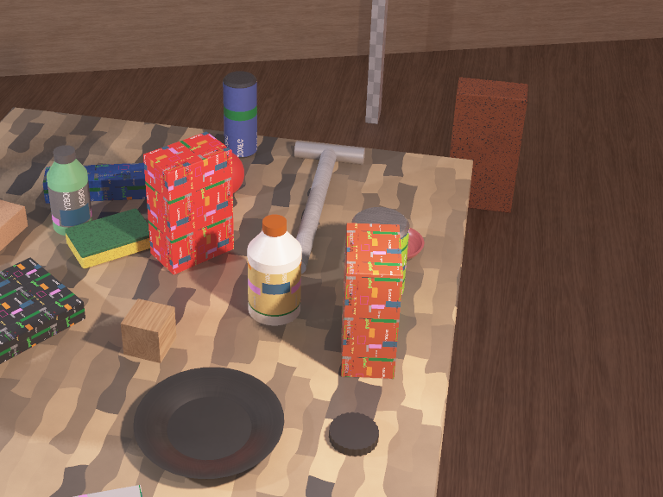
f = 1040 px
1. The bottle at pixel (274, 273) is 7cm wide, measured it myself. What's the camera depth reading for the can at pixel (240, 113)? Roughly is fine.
approx. 173cm
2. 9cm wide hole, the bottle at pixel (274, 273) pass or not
yes
